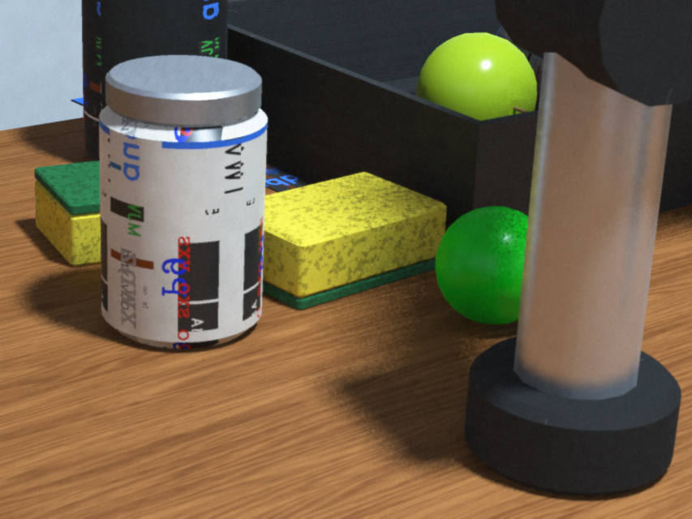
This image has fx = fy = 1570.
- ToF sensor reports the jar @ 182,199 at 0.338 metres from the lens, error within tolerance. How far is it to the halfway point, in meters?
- That would be 0.169 metres.
